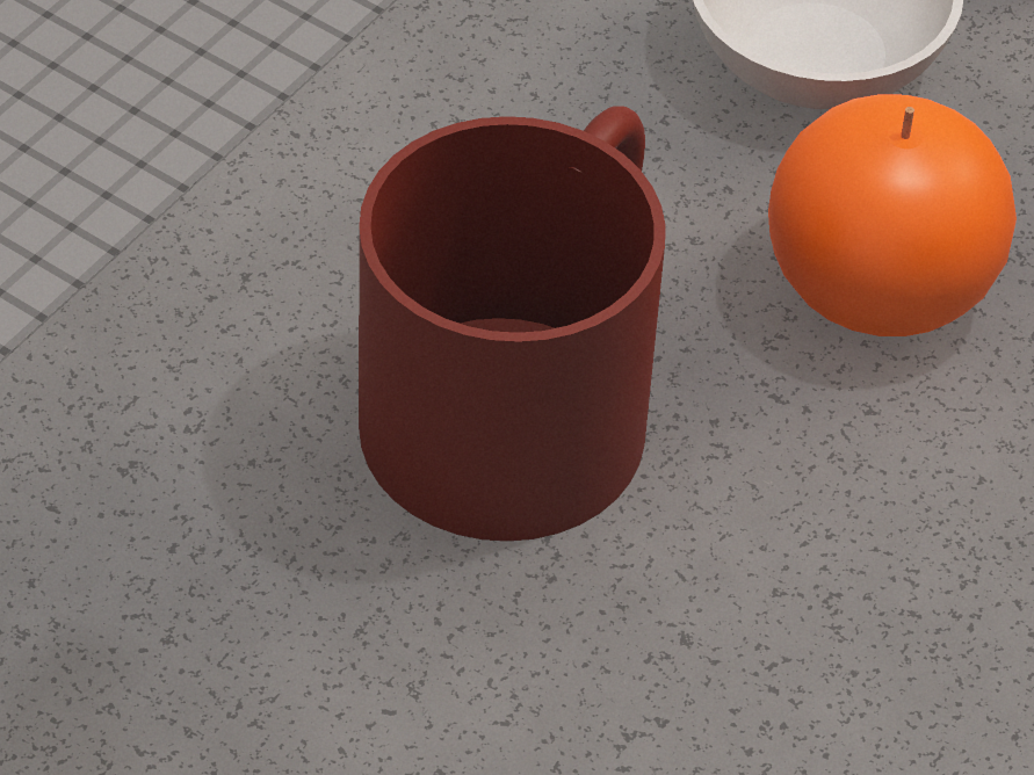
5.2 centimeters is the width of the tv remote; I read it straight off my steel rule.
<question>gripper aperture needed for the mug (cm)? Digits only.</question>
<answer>7.7</answer>
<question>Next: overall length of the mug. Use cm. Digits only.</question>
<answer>11.3</answer>
